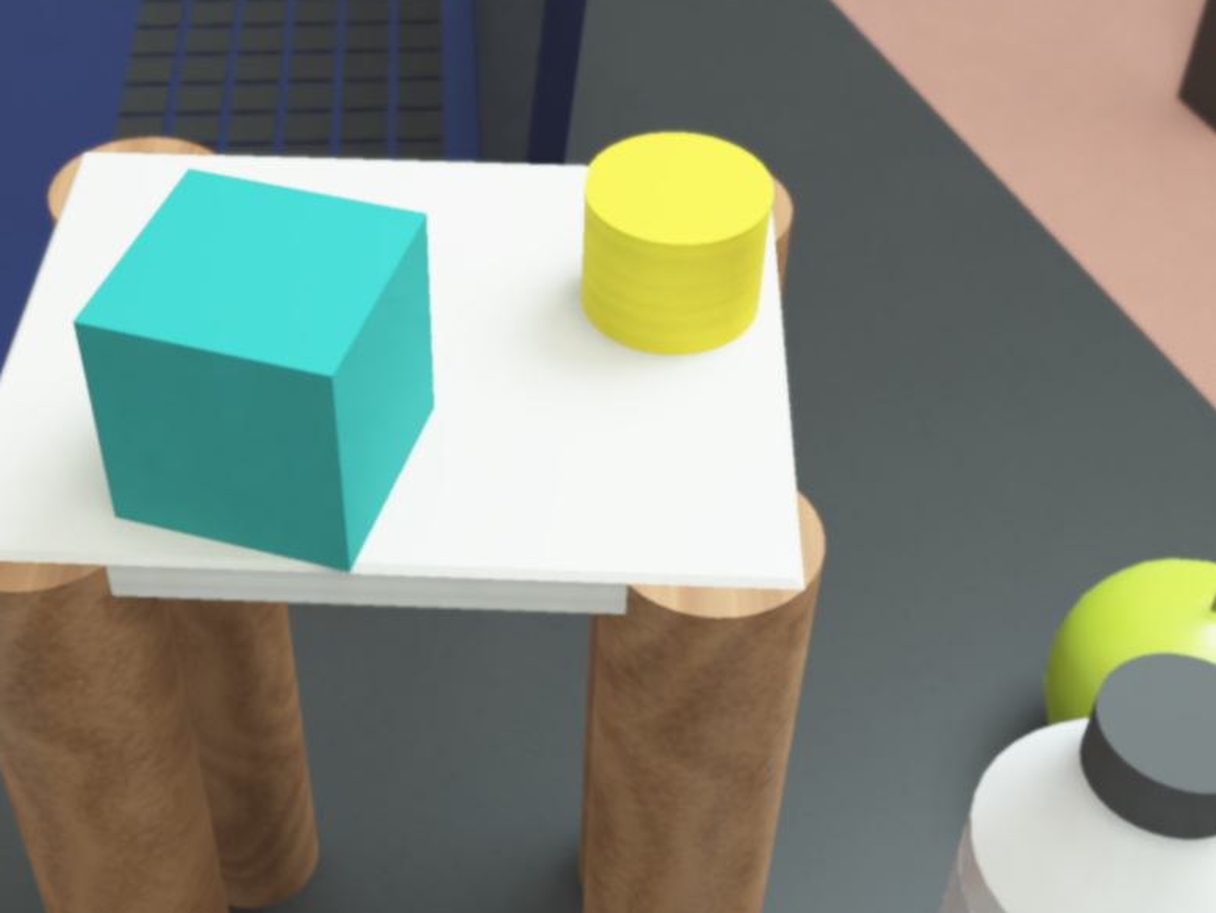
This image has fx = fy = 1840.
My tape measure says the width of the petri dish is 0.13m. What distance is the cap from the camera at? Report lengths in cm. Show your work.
Real span ≈ 2.6 cm
Edges: (582, 240), (766, 248)
Span in the image = sqrt((766 - 582)^2 + (248 - 240)^2) = 184 px
Depth = focal length * real span / span in the image = 1840 * 2.6 / 184 = 26.0 cm
